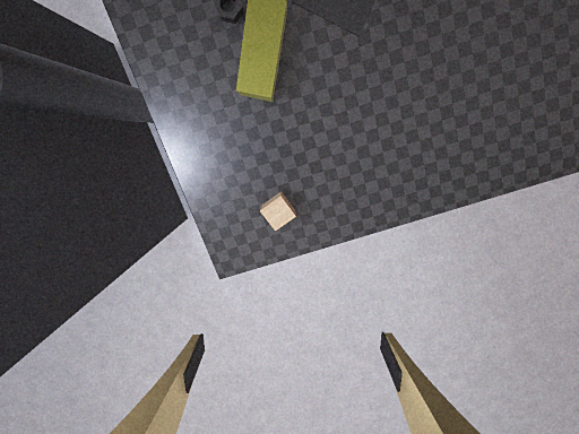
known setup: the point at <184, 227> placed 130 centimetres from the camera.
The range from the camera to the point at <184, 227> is 130 centimetres.
